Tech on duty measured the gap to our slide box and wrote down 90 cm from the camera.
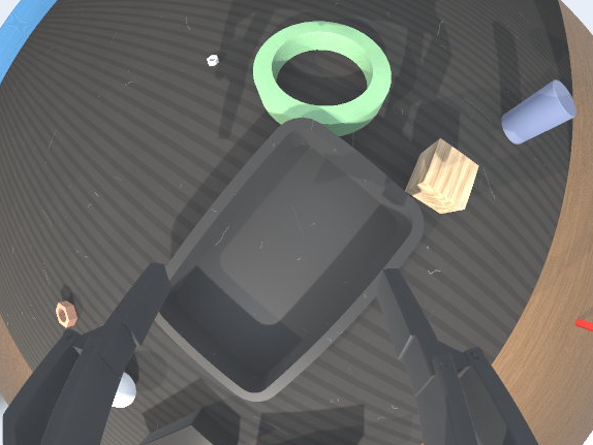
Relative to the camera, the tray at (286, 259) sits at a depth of 18 cm.
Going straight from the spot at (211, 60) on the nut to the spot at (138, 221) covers 16 cm.
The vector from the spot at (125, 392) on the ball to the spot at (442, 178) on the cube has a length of 31 cm.
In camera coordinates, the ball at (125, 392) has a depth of 15 cm.
